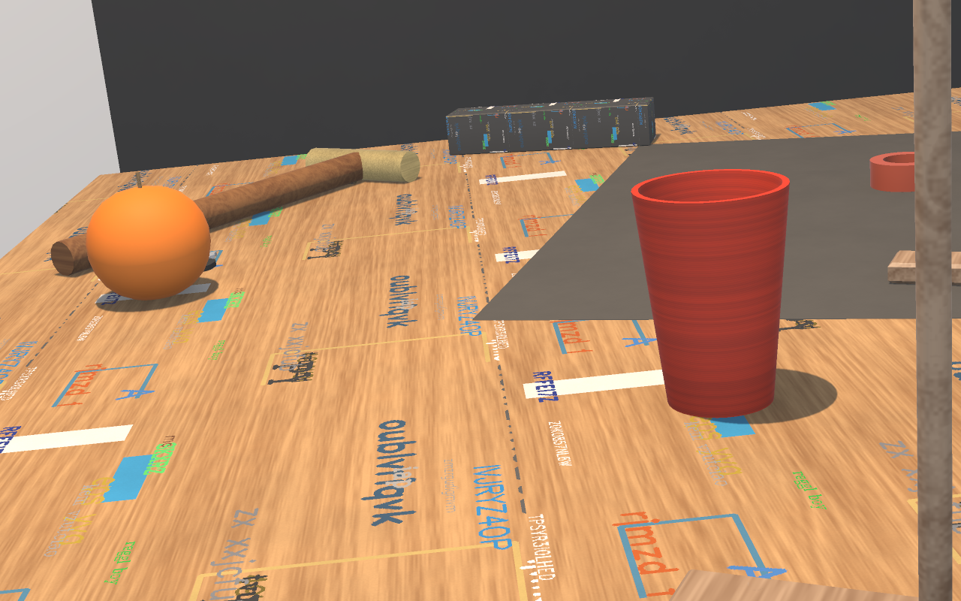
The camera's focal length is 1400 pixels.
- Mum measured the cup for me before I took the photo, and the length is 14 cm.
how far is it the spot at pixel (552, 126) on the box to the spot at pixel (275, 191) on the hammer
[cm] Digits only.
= 34.8
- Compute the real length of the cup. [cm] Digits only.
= 14
